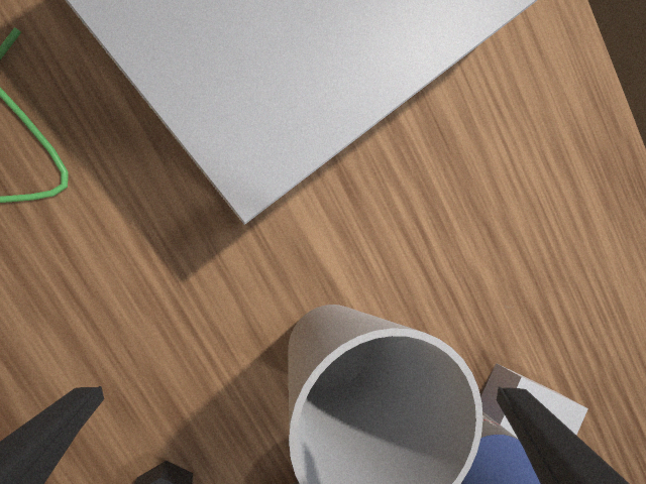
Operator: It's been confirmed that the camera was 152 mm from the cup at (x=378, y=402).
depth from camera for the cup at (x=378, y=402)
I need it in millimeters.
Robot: 152 mm
